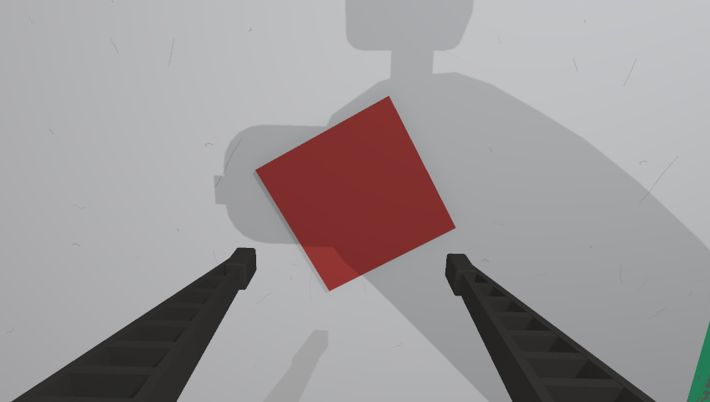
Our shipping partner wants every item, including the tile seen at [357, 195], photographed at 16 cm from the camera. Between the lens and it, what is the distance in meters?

approximately 0.253 m

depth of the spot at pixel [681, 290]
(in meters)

approximately 0.272 m

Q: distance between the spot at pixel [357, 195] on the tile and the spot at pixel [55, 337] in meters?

approximately 0.23 m

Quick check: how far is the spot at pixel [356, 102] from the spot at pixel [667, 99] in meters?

approximately 0.183 m

